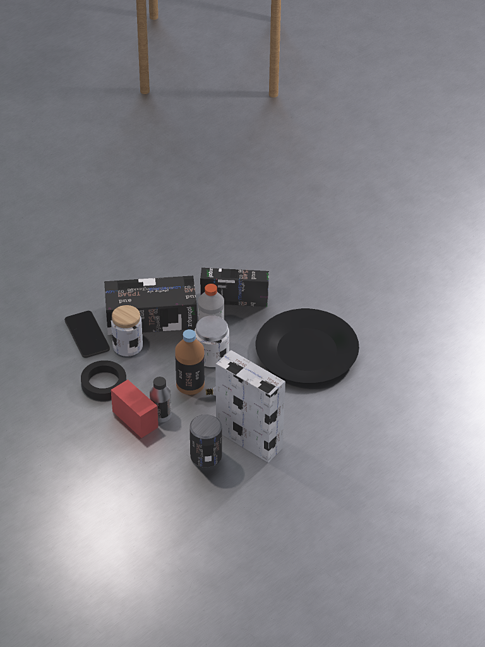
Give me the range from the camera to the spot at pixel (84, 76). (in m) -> 4.82m.
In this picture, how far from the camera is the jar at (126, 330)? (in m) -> 3.94m.
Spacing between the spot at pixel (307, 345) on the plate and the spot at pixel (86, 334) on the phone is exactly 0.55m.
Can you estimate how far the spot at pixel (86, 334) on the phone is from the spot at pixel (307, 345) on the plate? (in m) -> 0.55m.
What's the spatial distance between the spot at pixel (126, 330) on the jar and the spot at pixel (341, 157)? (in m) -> 0.96m.
